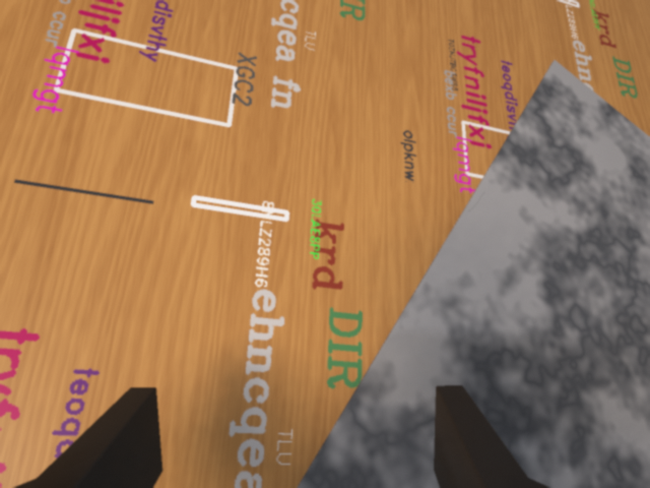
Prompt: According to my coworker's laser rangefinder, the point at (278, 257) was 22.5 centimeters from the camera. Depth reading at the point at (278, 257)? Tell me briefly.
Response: 22.5 centimeters from the camera.

